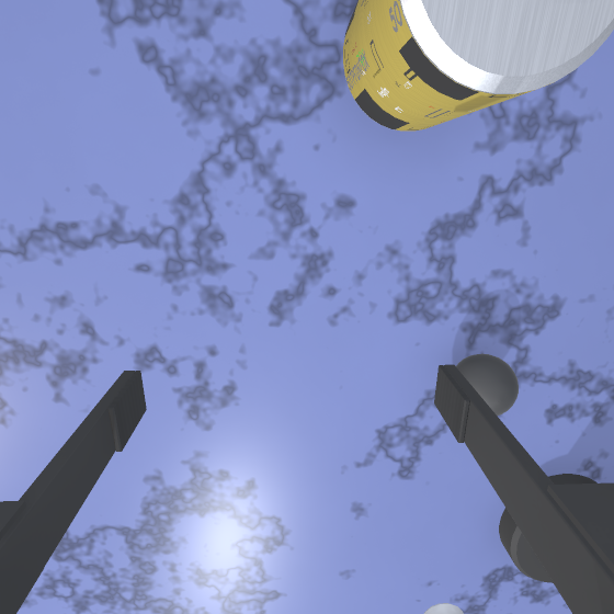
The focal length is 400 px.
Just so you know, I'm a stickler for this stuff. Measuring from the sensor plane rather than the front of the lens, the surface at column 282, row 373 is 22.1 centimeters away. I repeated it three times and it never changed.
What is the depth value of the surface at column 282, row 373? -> 22.1 centimeters
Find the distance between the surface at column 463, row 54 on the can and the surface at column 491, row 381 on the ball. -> approximately 14.9 centimeters
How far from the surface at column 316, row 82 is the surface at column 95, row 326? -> approximately 16 centimeters
